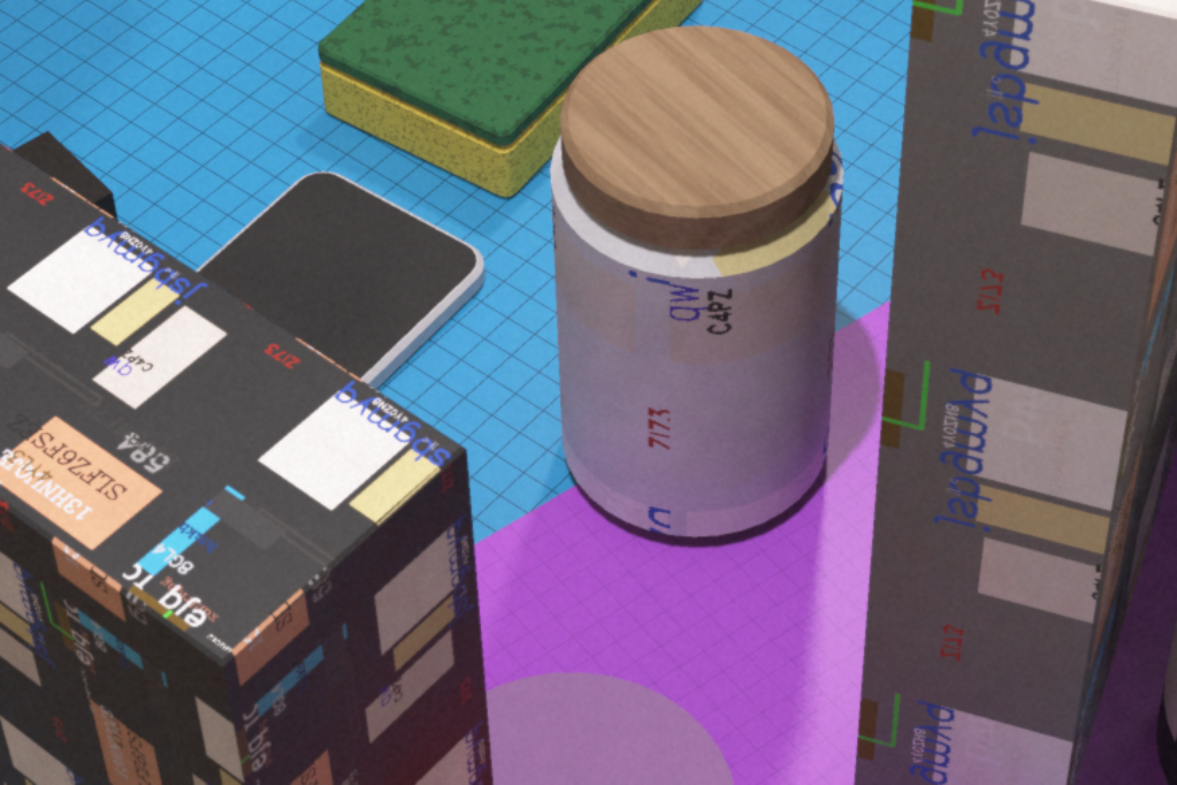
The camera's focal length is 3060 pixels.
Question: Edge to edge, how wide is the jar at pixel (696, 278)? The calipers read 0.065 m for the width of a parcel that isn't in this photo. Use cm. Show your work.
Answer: Distance from the camera ≈ 77.4 cm
Endpoints: (555, 280), (837, 280)
Apparent span = 837 - 555 = 282 px
Physical span = distance from the camera × apparent span / focal length = 77.4 × 282 / 3060 = 7.1 cm
